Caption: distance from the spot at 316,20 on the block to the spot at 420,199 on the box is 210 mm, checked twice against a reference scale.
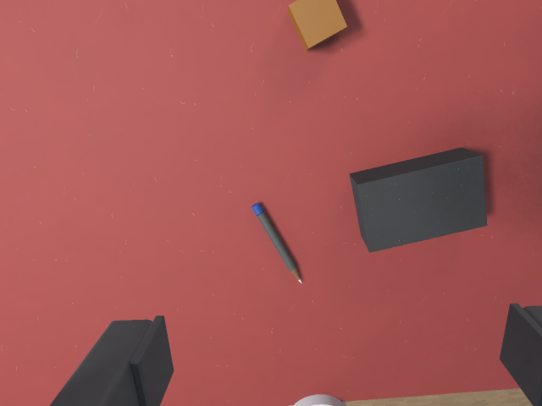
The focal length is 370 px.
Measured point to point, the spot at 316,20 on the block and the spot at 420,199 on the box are 210 mm apart.
